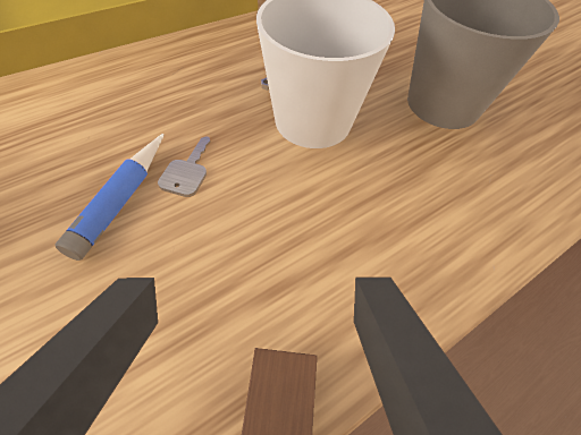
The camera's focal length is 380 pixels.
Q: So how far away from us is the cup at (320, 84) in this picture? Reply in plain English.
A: That's 9 inches.
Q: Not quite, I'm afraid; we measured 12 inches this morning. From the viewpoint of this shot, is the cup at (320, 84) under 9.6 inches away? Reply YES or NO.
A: NO
